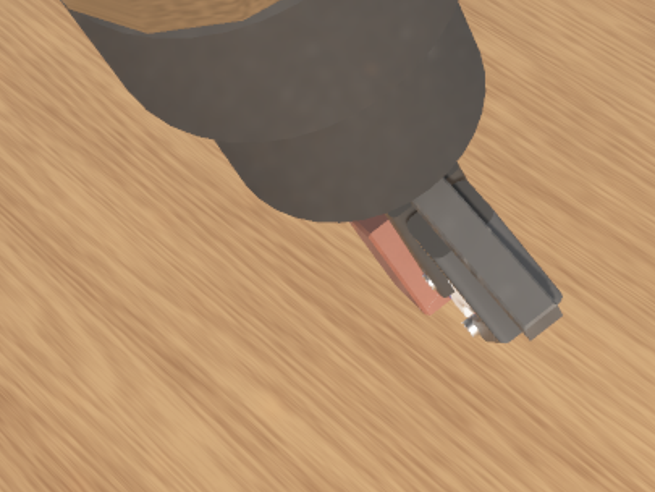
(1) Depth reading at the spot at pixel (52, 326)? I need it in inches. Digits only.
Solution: 25.1
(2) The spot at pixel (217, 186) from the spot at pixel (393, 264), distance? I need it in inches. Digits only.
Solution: 10.5
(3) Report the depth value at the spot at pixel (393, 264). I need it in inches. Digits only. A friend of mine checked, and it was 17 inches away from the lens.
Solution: 17
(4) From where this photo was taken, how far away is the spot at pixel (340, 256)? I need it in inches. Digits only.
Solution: 25.9
